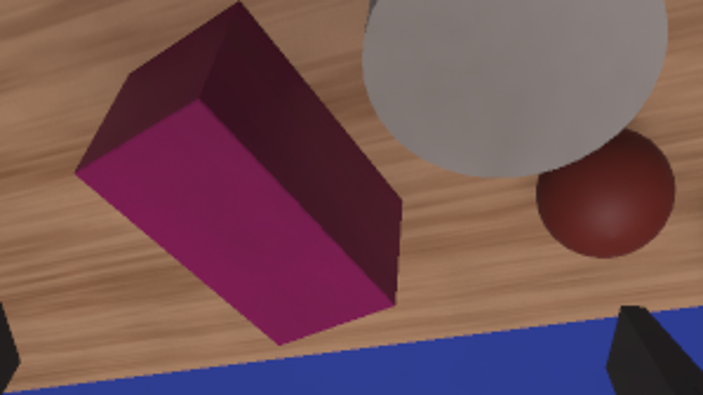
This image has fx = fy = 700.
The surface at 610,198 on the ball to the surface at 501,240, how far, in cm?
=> 6.9 cm
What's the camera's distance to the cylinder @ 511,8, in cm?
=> 14.2 cm
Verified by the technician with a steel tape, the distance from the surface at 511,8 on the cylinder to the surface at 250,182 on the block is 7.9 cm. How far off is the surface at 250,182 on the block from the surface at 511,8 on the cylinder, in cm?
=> 7.9 cm
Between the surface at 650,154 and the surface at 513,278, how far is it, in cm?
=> 8.8 cm
